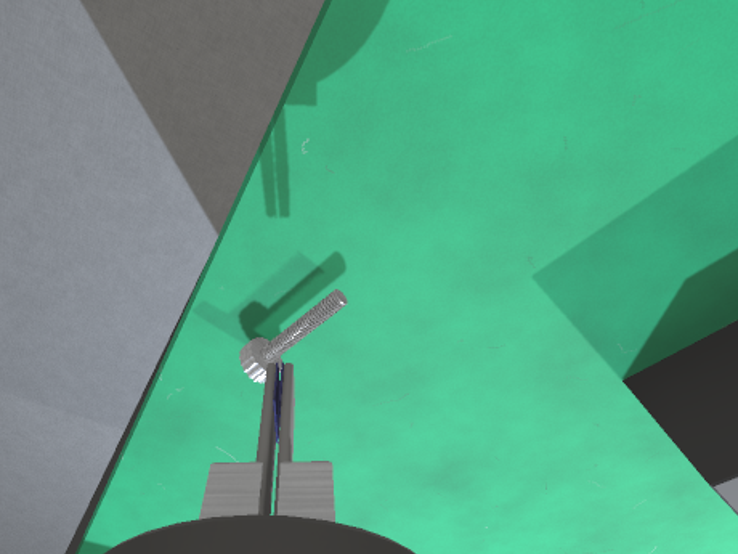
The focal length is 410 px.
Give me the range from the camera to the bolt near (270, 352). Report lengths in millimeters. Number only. 175
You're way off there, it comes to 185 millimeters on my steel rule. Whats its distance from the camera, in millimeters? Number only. 185
